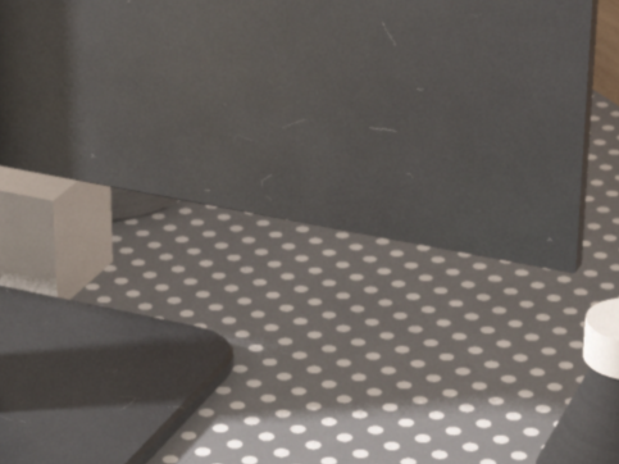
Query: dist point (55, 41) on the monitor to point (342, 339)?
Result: 22.6cm
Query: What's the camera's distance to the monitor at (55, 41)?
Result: 98cm
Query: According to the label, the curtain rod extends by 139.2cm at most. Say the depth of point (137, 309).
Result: 115.3cm
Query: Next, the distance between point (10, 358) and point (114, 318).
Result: 5.8cm
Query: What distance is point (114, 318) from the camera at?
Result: 112.3cm
